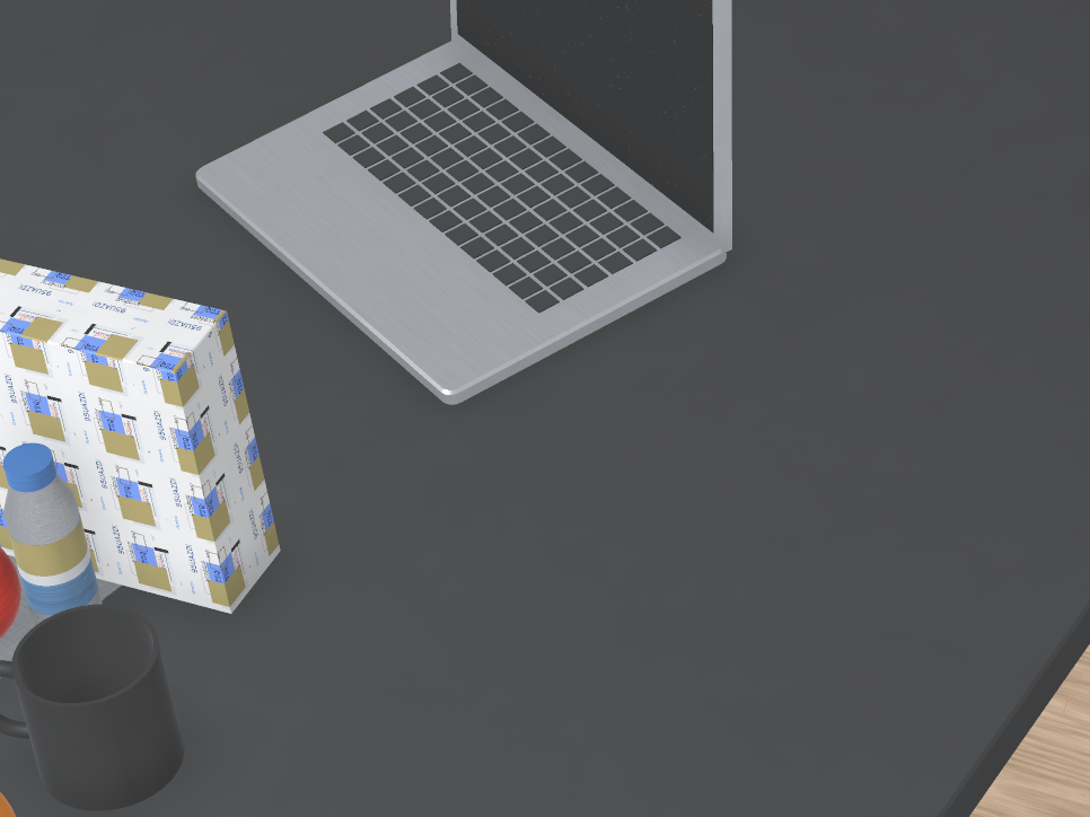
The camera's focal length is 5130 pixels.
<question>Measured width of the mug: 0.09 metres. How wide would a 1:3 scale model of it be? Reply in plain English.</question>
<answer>It works out to 0.03 metres.</answer>
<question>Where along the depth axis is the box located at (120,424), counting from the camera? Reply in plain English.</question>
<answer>The range from the camera to the box located at (120,424) is 2.88 metres.</answer>
